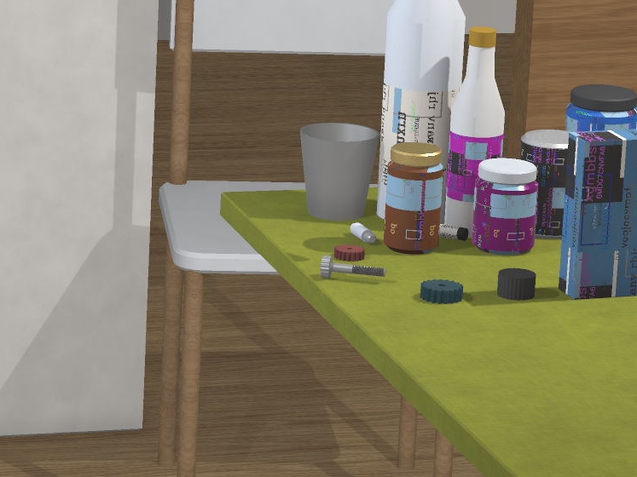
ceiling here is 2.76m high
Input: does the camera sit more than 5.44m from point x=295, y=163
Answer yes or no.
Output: yes
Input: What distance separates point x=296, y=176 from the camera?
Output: 7.74m
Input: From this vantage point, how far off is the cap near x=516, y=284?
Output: 4.01m
